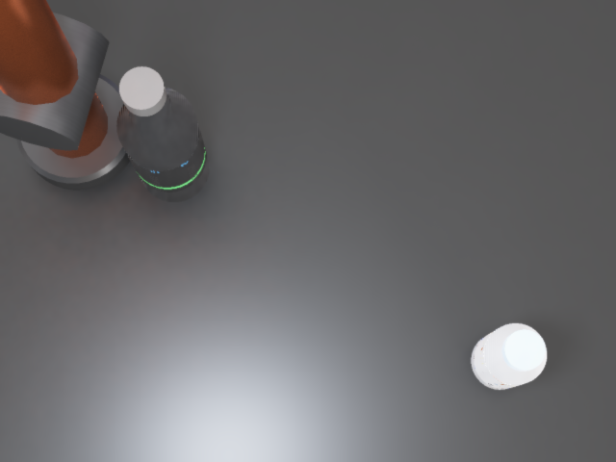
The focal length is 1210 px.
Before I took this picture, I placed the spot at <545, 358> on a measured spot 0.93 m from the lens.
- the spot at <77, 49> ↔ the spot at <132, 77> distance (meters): 0.08
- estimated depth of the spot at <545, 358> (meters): 0.93
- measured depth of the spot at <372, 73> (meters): 1.06
